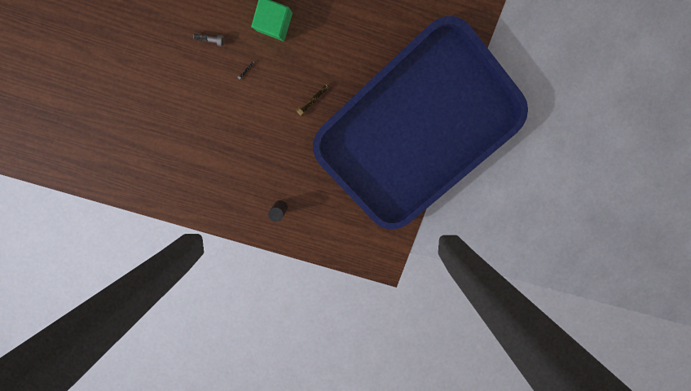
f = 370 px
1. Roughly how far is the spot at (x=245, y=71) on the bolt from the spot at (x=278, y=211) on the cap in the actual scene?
15.8 cm
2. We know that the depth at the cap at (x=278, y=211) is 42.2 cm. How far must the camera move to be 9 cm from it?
33.2 cm
